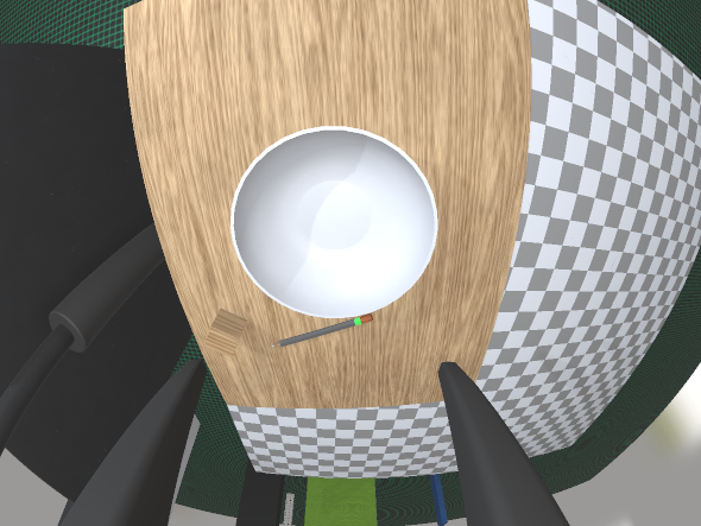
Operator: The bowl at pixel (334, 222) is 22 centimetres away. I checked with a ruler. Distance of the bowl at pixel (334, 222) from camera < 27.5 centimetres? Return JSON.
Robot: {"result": true}
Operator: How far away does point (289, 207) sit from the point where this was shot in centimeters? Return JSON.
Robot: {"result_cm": 21.3}
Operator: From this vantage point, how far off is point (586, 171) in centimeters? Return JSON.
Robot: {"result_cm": 20.2}
